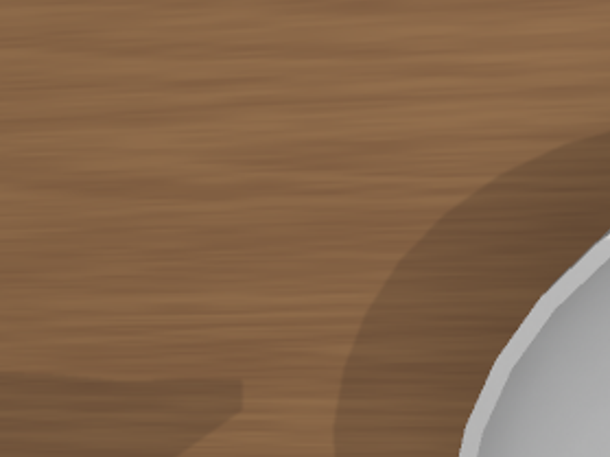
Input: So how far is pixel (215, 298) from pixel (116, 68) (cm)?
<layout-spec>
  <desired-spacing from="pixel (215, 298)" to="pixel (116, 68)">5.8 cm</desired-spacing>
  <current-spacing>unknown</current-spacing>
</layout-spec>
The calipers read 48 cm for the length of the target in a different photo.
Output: The segment joining pixel (215, 298) and pixel (116, 68) has a length of 5 cm.
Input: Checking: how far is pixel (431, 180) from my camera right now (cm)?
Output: Measured from the camera, pixel (431, 180) is 26.3 cm away.
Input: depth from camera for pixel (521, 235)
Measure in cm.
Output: Pixel (521, 235) sits 26.1 cm from the camera.
